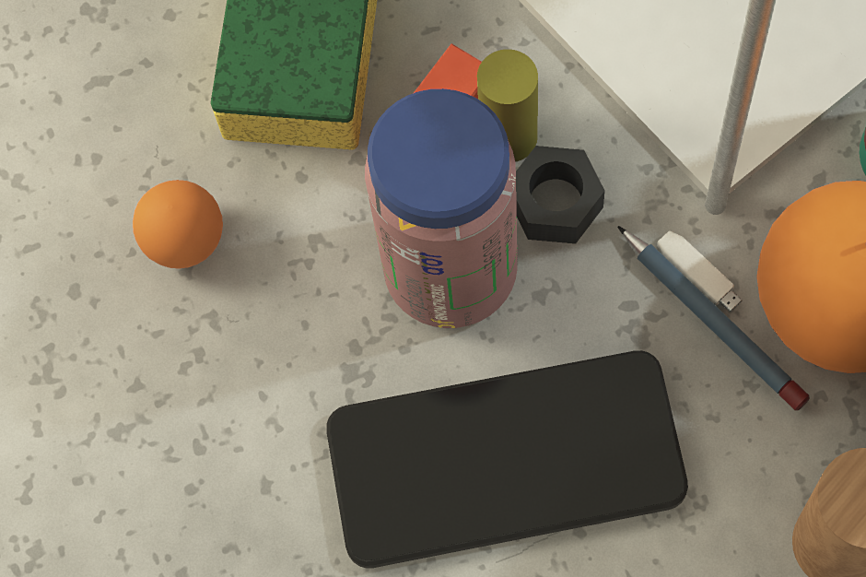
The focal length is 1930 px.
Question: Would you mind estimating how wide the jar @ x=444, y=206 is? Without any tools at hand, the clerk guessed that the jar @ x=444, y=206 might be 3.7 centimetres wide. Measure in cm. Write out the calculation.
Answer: Depth ~ 77.8 cm
Edges: (371, 209), (516, 206)
Span in pixels = sqrt((516 - 371)**2 + (209 - 206)**2) = 145 px
Actual span = depth * span in pixels / focal length = 77.8 * 145 / 1930 = 5.8 cm
